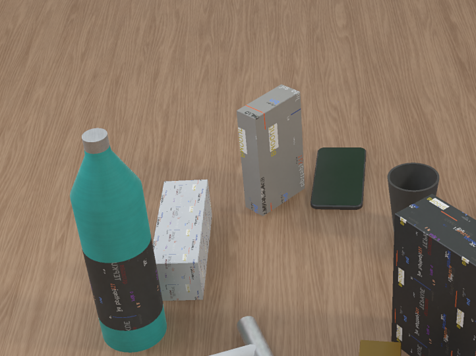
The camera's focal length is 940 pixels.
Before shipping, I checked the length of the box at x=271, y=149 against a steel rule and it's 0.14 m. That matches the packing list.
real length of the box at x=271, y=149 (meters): 0.14
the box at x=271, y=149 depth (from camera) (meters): 1.06
